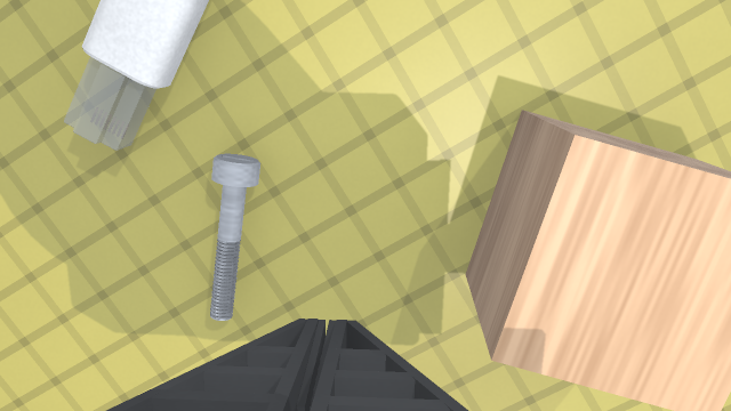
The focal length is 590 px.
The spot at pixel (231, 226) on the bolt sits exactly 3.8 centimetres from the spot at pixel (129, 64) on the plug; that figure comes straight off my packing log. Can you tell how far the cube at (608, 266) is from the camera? 9.1 centimetres
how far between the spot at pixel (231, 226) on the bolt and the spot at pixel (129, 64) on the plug 3.8 centimetres
